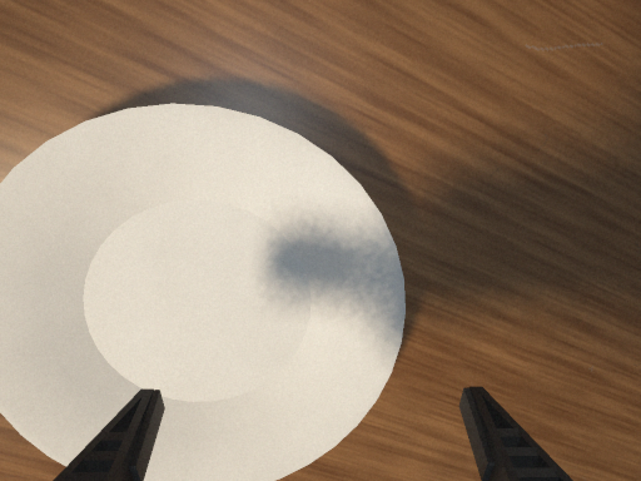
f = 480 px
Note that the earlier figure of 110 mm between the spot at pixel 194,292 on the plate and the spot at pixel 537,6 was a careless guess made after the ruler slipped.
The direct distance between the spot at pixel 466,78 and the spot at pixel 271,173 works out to 75 mm.
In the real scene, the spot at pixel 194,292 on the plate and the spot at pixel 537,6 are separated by 153 mm, point to point.
